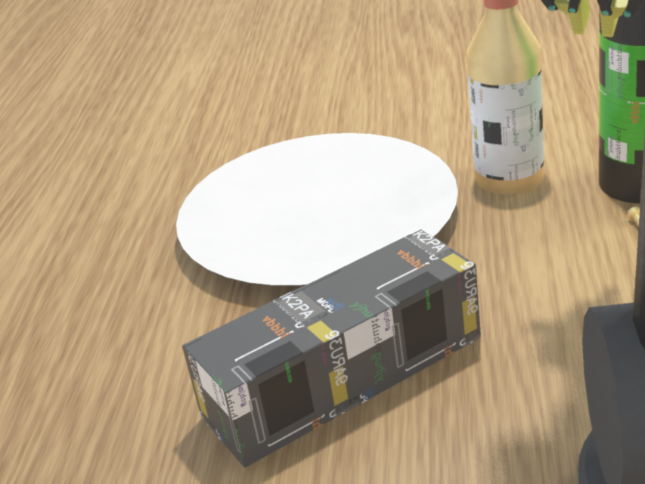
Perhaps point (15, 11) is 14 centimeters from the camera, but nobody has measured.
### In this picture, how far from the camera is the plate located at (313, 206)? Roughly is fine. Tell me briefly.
101 centimeters or so.

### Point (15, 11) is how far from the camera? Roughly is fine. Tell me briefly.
Approximately 161 centimeters.

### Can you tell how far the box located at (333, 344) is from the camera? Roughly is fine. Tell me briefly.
Roughly 74 centimeters from the viewpoint.

